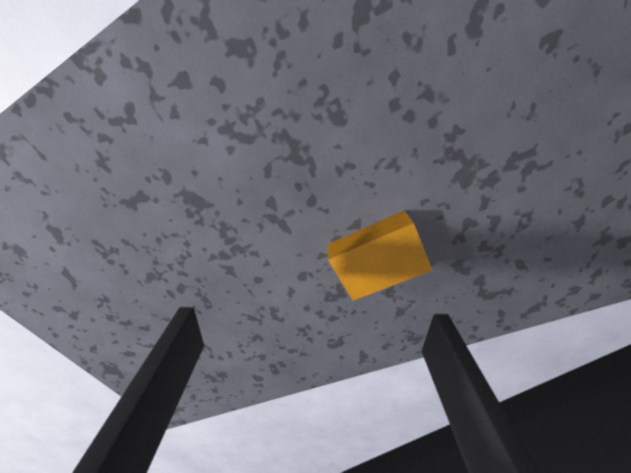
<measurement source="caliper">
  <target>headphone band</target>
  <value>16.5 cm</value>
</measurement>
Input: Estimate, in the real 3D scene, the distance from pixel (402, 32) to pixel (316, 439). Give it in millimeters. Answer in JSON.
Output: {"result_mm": 366}
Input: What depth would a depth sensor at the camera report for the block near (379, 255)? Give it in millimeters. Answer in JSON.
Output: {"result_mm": 153}
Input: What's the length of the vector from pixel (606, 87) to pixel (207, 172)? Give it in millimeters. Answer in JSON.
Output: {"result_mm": 208}
